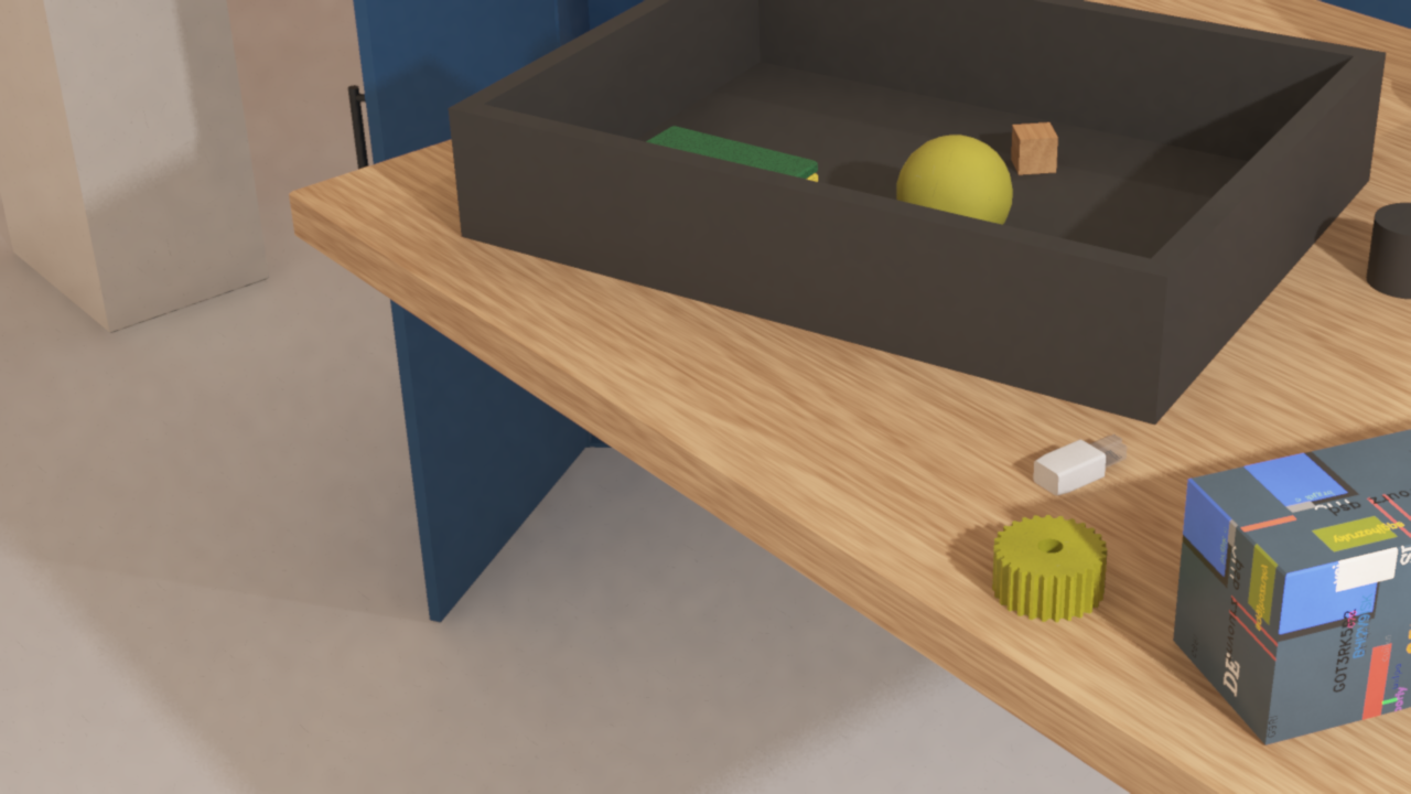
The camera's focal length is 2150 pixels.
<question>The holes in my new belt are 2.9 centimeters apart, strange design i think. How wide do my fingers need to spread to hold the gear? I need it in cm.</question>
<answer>4.3 centimeters.</answer>
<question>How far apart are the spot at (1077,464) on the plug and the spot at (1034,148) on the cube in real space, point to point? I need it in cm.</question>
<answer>32 centimeters.</answer>
